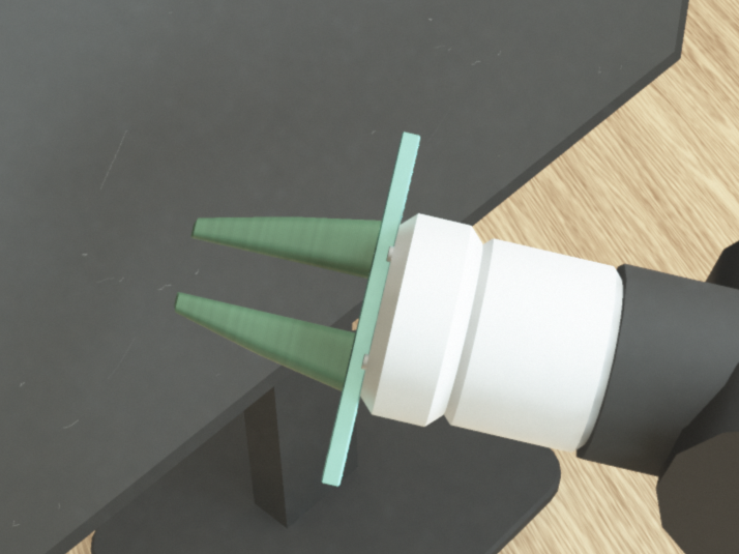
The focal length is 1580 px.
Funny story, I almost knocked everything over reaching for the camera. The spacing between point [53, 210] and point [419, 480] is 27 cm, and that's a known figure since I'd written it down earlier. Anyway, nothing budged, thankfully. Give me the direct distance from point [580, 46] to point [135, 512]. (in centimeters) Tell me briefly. Straight line: 26 cm.
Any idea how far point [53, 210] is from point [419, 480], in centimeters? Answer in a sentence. It's 27 cm, as stated.
